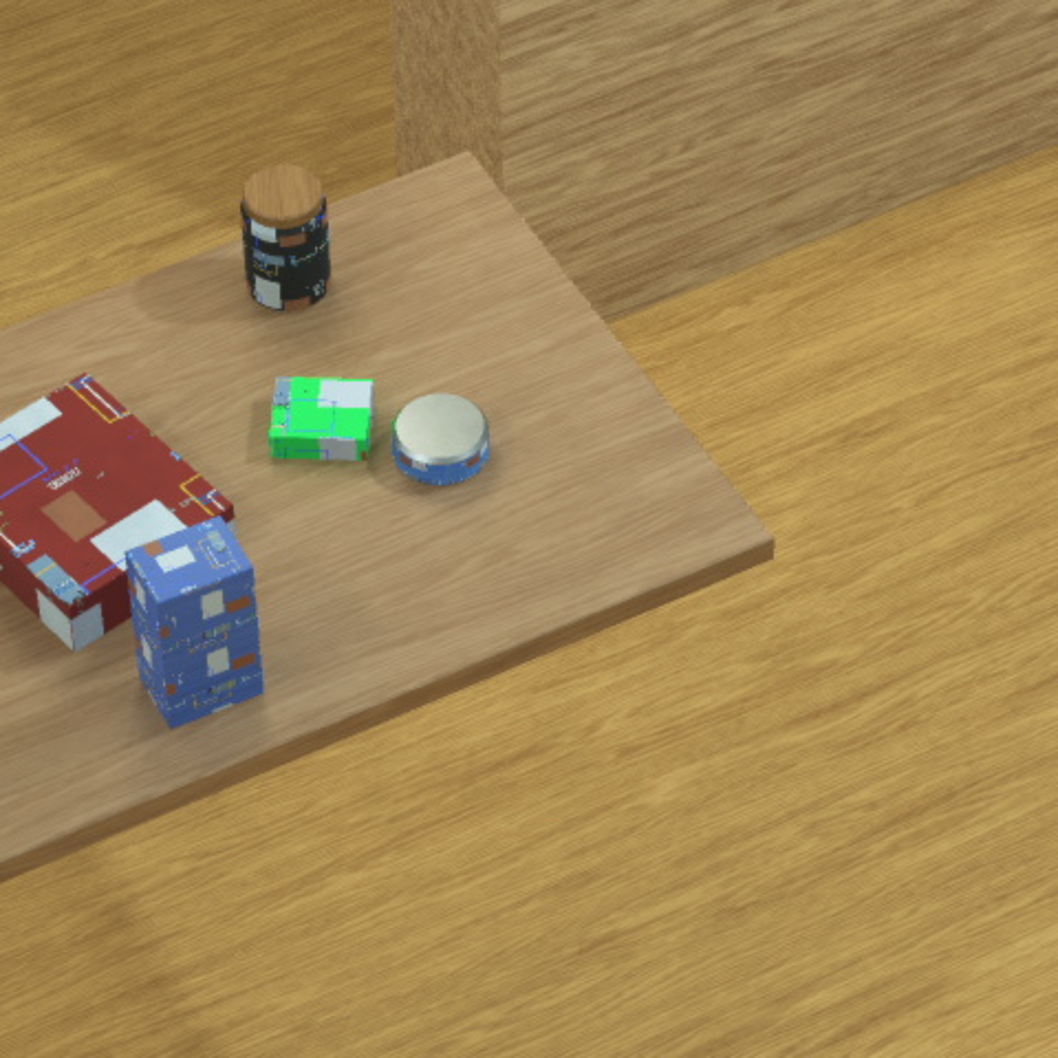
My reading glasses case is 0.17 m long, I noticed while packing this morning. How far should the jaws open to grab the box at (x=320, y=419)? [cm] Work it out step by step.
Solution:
Distance from the camera ~ 394.9 cm
Edge pixels: (272, 416), (371, 420)
Apparent size = sqrt((371 - 272)**2 + (420 - 416)**2) = 99 px
Focal length ~ 4520 px
Actual size = distance from the camera * apparent size / focal length = 394.9 * 99 / 4520 = 8.6 cm
